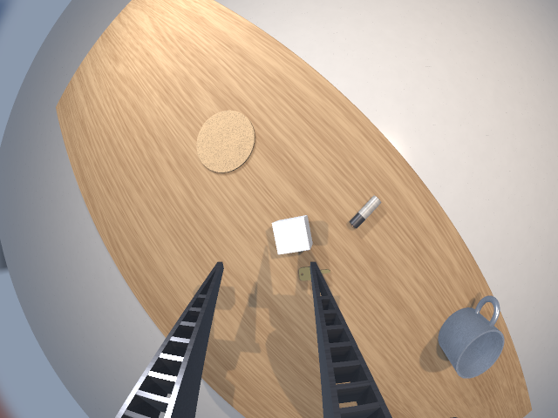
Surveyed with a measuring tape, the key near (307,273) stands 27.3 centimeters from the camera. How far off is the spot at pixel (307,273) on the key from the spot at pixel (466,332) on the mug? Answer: 21.2 centimeters
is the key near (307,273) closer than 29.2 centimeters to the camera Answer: yes
